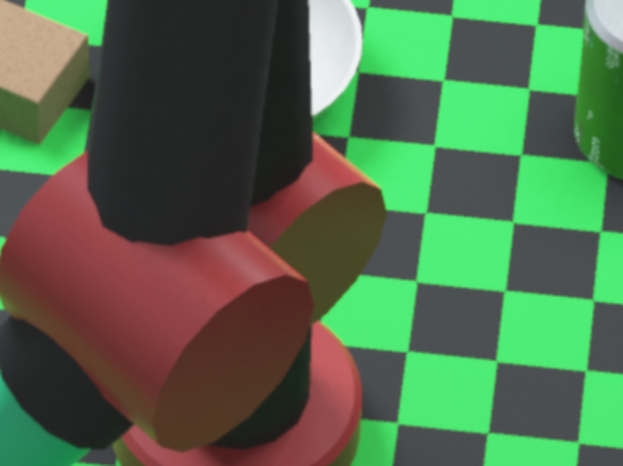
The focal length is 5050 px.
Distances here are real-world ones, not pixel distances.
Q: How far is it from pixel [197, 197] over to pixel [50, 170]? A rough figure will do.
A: It comes to 0.5 m.
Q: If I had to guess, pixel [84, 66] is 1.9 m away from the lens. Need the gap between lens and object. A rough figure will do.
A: Approximately 2.8 m.
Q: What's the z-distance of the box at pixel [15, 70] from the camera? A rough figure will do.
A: About 2.7 m.
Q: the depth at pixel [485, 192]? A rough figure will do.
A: Approximately 2.7 m.
